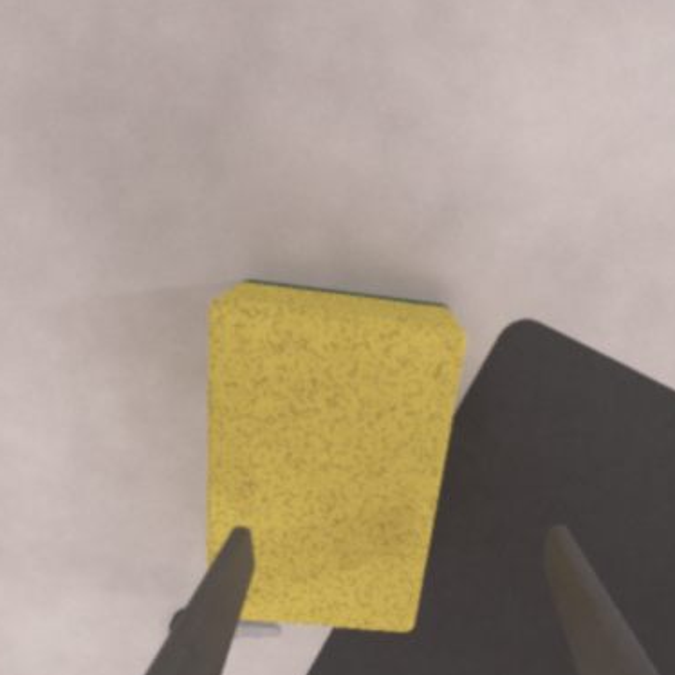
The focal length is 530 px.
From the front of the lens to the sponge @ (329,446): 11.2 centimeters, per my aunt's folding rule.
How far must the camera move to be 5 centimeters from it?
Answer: 6.2 centimeters
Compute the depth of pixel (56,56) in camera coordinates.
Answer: 12.4 centimeters
